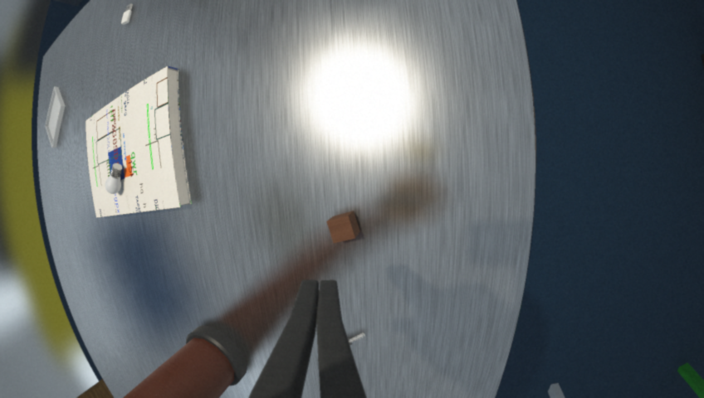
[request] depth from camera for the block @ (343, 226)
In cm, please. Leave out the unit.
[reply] 21.7
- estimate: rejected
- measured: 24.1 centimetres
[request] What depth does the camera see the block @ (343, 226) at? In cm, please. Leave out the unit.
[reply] 24.1
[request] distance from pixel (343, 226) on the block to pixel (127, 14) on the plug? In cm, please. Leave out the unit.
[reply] 47.9
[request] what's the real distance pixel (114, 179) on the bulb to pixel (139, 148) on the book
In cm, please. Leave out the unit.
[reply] 6.3
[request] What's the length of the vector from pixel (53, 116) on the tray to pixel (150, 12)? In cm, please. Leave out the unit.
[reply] 45.3
